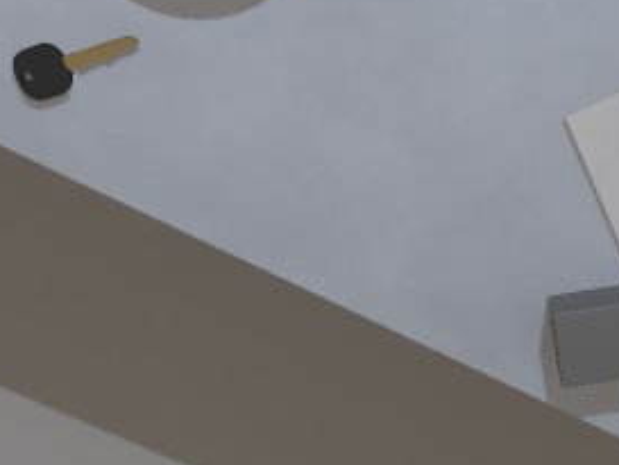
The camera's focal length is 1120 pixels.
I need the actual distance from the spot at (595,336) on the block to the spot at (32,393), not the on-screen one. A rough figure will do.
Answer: 15 in
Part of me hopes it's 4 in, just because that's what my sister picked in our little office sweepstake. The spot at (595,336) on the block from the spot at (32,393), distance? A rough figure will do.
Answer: 15 in
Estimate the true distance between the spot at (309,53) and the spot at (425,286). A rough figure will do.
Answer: 4 in
